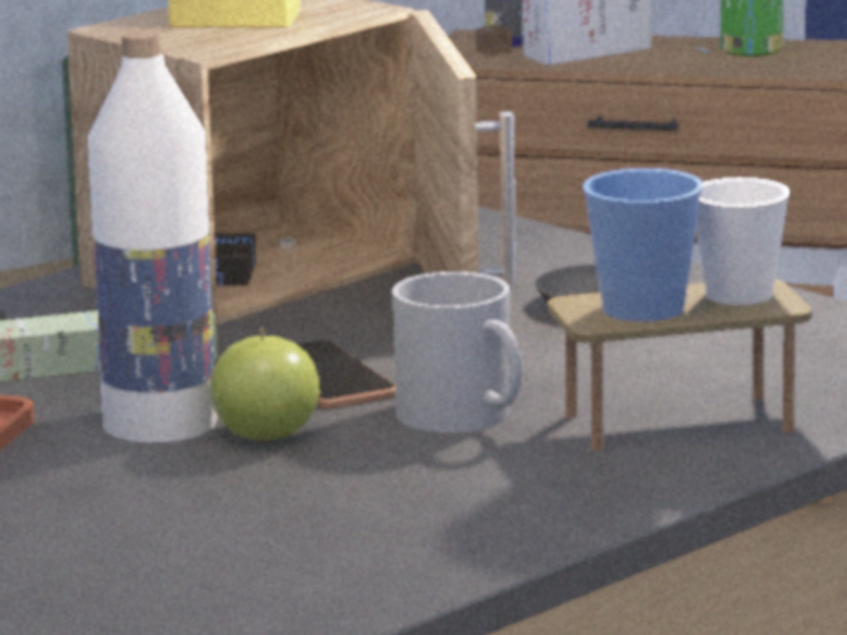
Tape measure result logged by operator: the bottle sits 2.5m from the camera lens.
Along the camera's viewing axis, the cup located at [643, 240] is 2.45m out.
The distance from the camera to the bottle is 2.5m.
